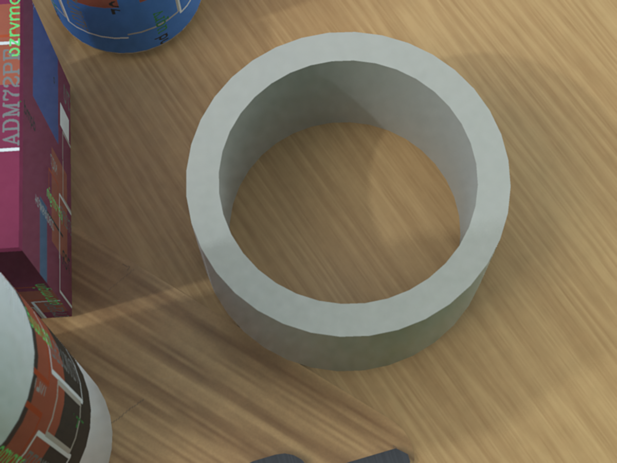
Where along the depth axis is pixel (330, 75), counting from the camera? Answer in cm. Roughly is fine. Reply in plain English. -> 39cm from the camera.
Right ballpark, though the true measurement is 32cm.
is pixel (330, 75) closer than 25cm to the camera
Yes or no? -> no
